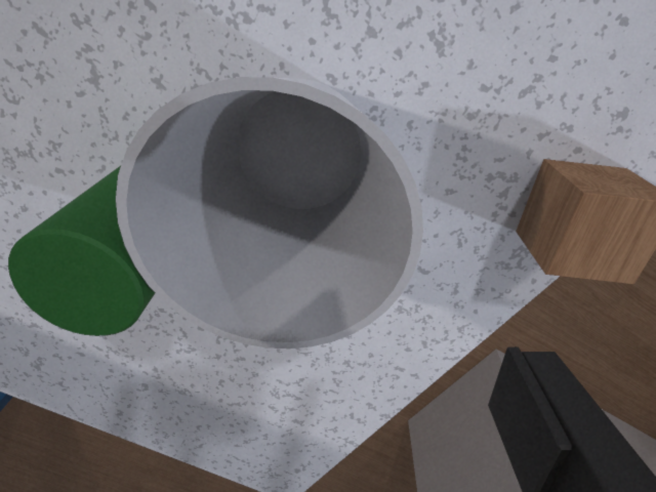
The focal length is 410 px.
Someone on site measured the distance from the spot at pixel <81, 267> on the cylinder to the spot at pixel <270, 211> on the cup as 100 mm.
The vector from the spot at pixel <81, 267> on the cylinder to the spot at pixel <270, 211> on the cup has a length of 100 mm.
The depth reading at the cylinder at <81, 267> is 150 mm.
